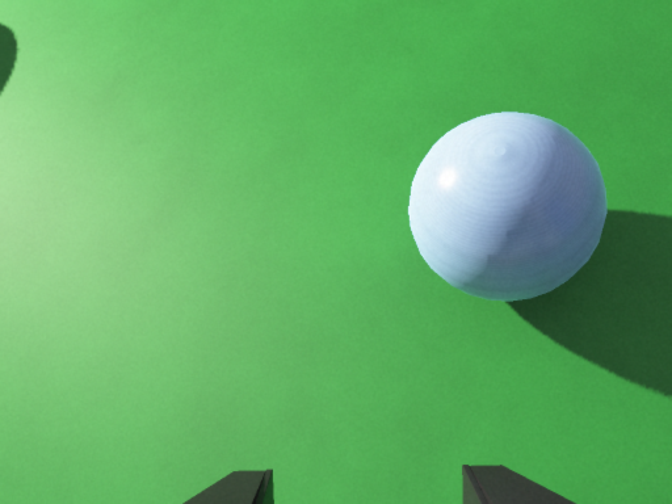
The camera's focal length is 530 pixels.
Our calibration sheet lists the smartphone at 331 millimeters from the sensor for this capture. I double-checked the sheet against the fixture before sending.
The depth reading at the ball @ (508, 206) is 119 millimeters.
